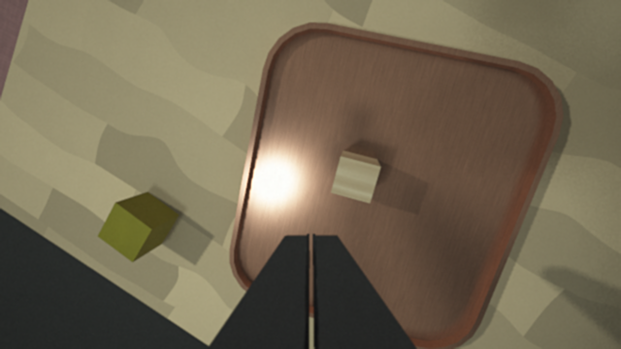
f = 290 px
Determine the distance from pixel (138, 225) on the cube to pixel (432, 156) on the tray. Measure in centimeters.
Somewhere around 22.5cm.
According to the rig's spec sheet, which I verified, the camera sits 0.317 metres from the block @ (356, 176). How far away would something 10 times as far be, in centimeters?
That comes to 317cm.
